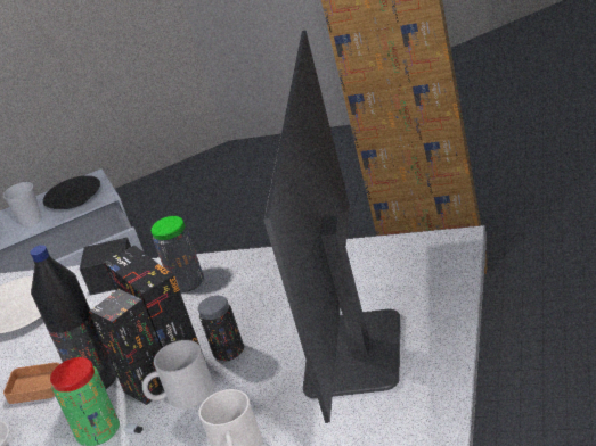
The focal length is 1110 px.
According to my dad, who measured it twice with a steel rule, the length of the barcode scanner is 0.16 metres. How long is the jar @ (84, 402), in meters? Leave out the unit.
0.16

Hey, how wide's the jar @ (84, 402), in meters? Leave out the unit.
0.08

